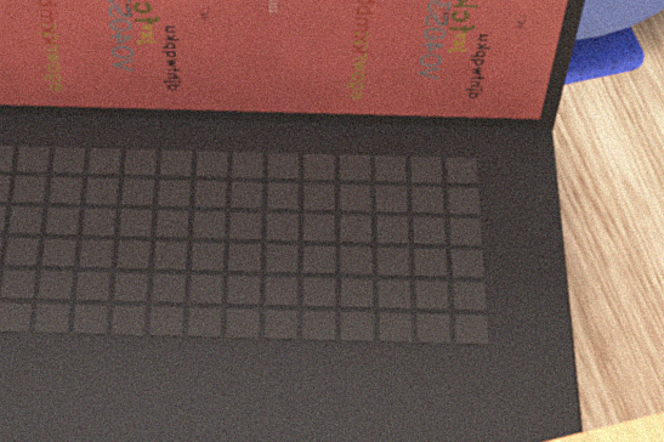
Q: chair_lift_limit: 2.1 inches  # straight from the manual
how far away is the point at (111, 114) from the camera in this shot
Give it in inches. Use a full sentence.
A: The point at (111, 114) has a depth from the camera of 33.1 inches.
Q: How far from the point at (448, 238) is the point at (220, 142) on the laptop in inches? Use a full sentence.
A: The Euclidean distance from the point at (220, 142) on the laptop to the point at (448, 238) measures 5.2 inches.
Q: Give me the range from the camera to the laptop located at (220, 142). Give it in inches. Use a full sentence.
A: The distance from the camera to the laptop located at (220, 142) is 32.9 inches.
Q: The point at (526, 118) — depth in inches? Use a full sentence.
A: The point at (526, 118) has a depth from the camera of 33.3 inches.
